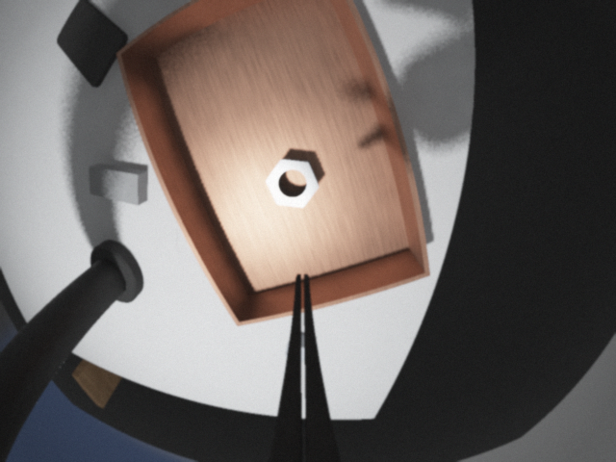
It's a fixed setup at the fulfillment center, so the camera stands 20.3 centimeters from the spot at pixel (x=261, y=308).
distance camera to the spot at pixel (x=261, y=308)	20.3 centimeters.
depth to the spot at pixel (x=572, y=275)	86 centimeters.
